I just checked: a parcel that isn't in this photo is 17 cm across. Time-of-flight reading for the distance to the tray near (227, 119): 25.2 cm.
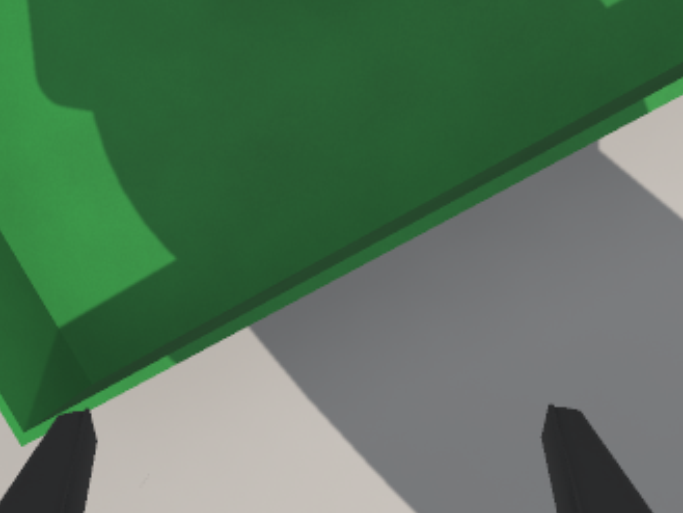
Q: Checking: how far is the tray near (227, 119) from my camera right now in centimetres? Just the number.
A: 25.2
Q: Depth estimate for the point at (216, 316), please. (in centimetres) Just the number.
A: 26.4
